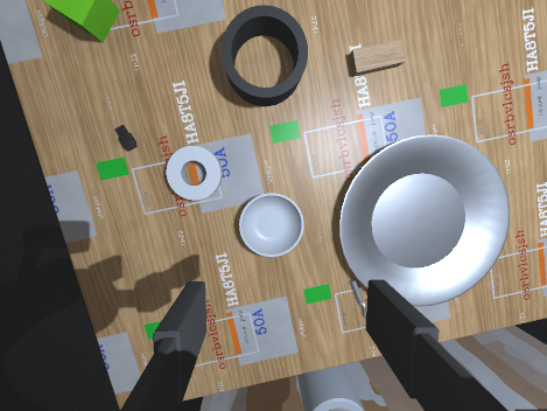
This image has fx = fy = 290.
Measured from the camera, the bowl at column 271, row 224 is 0.4 metres away.
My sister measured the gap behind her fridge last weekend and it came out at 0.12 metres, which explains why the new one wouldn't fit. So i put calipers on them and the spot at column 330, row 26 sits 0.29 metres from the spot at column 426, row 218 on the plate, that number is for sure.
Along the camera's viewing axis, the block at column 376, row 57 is 0.37 metres out.
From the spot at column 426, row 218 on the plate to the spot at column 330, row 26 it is 0.29 metres.
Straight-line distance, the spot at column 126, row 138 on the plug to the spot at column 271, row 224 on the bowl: 0.22 metres.
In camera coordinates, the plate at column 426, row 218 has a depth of 0.41 metres.
